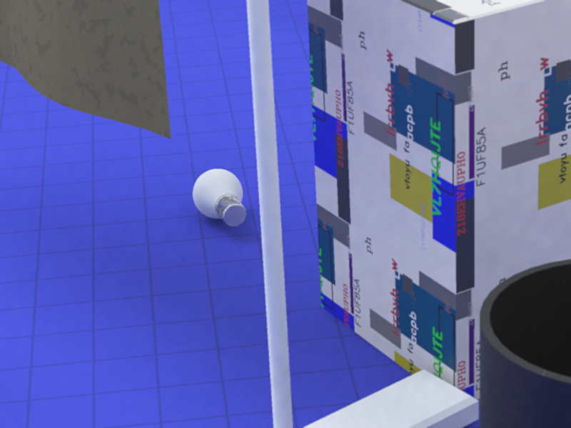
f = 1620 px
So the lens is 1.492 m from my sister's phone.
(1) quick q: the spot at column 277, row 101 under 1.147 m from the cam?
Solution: yes
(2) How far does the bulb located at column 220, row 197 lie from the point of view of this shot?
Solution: Somewhere near 0.762 m.
